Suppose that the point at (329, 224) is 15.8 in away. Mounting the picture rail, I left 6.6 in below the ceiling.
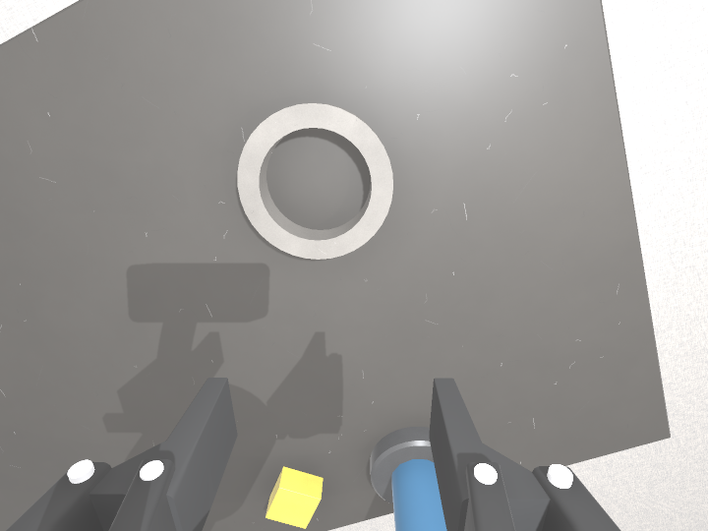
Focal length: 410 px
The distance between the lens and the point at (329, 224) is 15.8 in.
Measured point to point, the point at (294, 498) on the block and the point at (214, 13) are 20.8 in apart.
